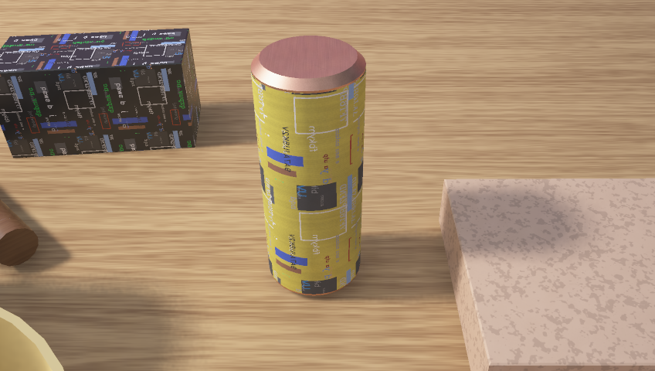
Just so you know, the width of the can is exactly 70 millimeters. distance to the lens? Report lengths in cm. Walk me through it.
True span ≈ 7.0 cm (as stated)
Edges: (259, 165), (362, 165)
Span in the image = 362 − 259 = 103 px
Focal length ≈ 620 px
Depth = focal length × true span ÷ span in the image = 620 × 7.0 ÷ 103 = 42.1 cm
